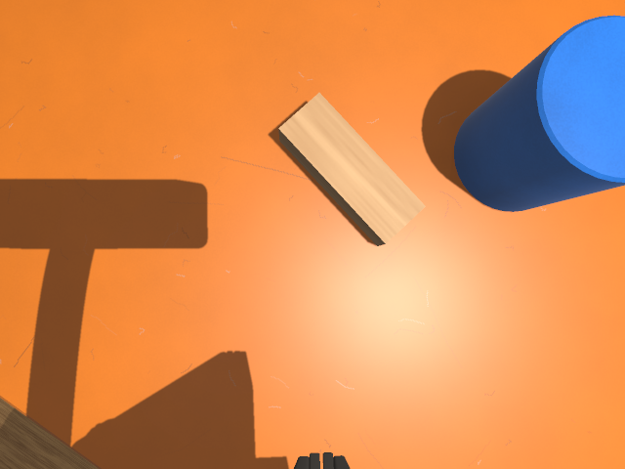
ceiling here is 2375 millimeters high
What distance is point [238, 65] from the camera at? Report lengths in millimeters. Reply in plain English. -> It's roughly 232 millimeters from the lens.
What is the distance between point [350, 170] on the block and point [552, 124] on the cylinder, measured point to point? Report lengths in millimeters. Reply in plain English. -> I'd say 85 millimeters.
